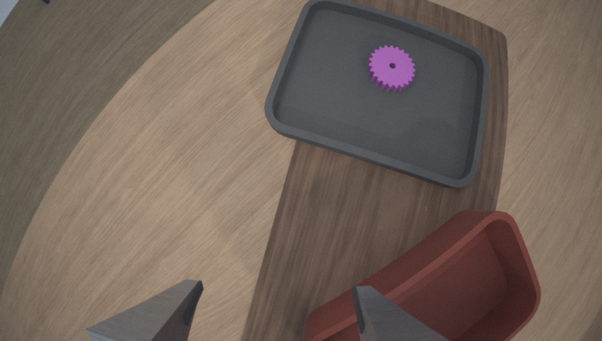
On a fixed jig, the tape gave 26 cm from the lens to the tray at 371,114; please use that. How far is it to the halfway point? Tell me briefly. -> That comes to 13 cm.
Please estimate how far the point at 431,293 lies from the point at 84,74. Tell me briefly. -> It comes to 210.6 cm.
